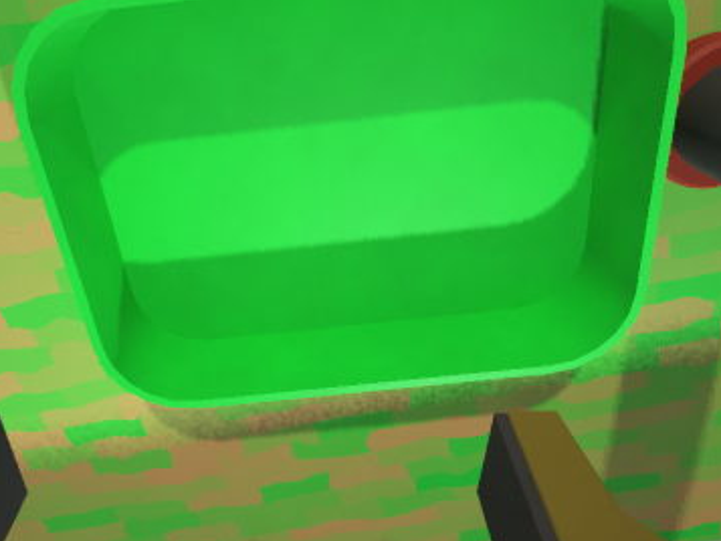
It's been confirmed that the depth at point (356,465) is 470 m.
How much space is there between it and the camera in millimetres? About 472 mm, going by the photo. Is 470 m a typo?
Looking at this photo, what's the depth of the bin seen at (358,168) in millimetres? About 344 mm
